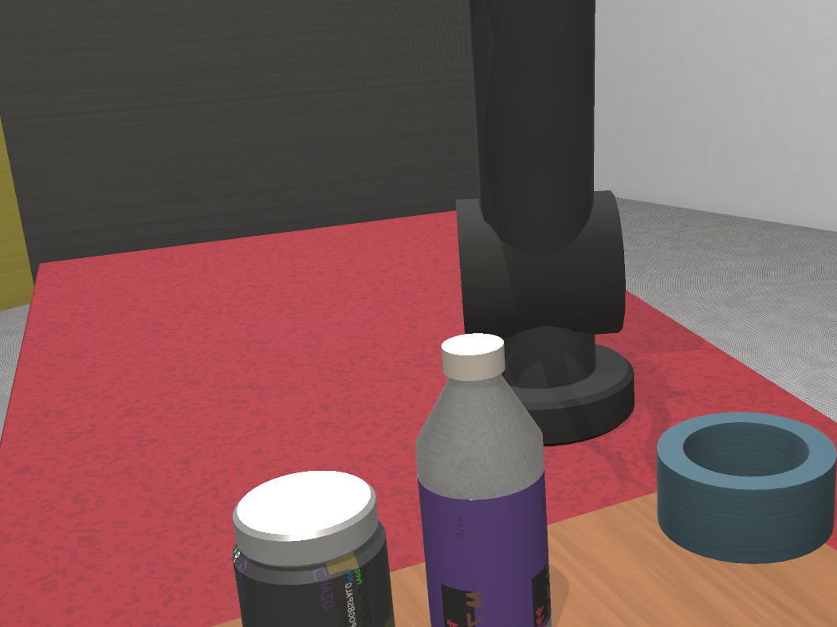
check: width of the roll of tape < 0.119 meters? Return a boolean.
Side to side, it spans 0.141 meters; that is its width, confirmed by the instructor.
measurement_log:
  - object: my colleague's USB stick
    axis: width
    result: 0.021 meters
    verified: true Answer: false
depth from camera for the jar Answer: 0.588 meters
